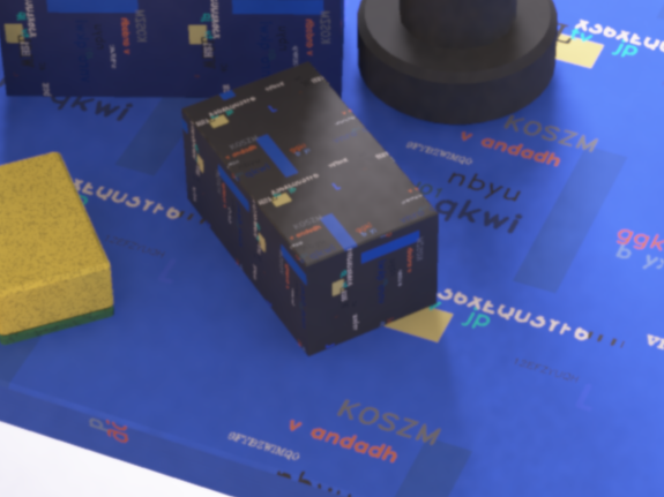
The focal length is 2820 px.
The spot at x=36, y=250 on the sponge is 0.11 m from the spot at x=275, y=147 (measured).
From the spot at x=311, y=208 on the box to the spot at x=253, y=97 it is 0.07 m.
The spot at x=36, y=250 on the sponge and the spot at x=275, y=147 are 0.11 m apart.
